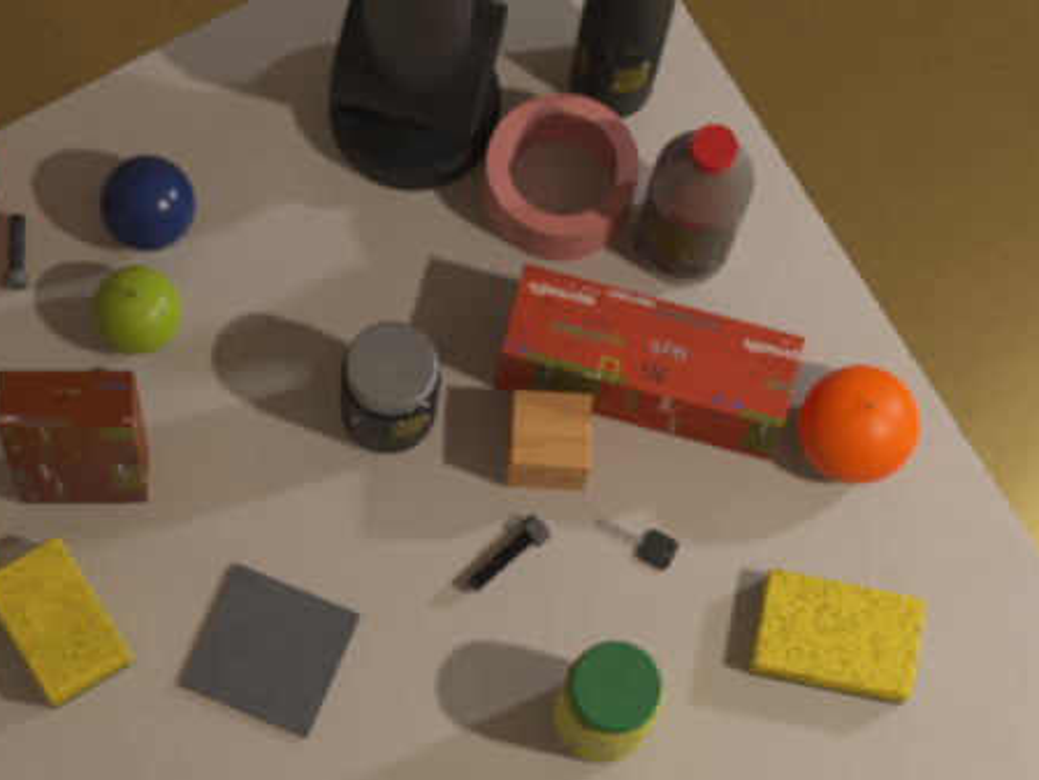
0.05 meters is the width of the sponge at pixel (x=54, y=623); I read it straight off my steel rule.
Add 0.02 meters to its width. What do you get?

0.07 meters

